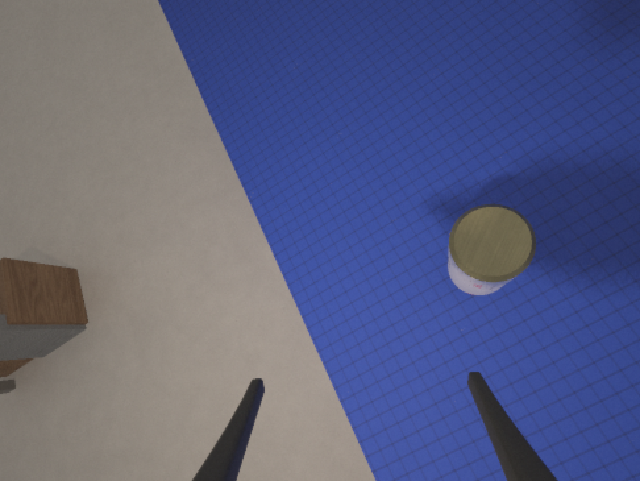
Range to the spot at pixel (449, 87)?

Approx. 42.3 centimetres.

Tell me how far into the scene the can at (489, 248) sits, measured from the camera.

Approx. 24.3 centimetres.

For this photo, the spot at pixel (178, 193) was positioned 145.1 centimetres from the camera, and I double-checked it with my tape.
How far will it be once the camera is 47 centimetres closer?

98.1 centimetres.

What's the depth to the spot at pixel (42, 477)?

Approx. 133.1 centimetres.

